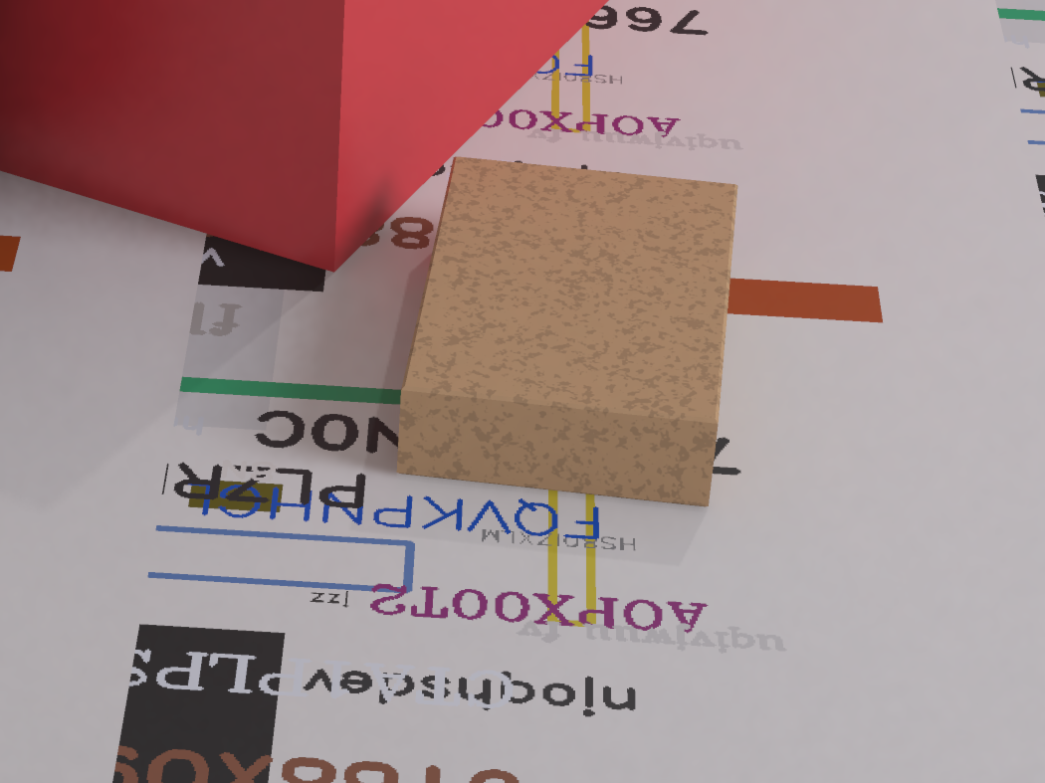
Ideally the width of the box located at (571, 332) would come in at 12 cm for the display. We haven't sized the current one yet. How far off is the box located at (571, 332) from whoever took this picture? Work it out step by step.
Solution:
Physical size ≈ 7.4 cm
Opposite edges: (418, 315), (723, 345)
Size in the image = √((723 − 418)² + (345 − 315)²) = 306 px
Focal length ≈ 3370 px
Distance = focal length × physical size ÷ size in the image = 3370 × 7.4 ÷ 306 = 81.5 cm
